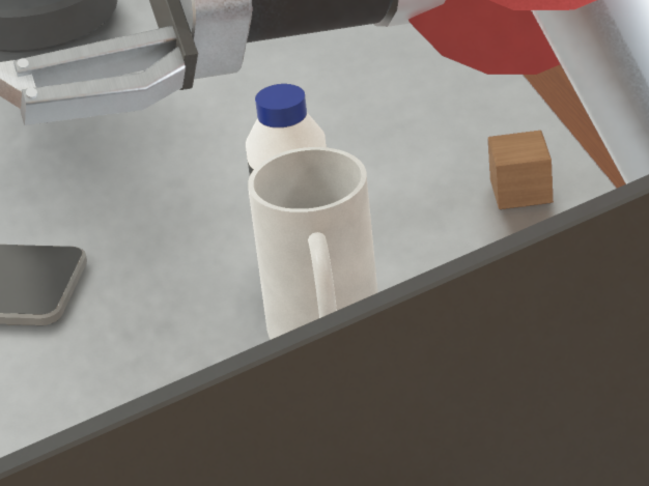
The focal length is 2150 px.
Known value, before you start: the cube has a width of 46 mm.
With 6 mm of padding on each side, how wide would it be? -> 58 mm.
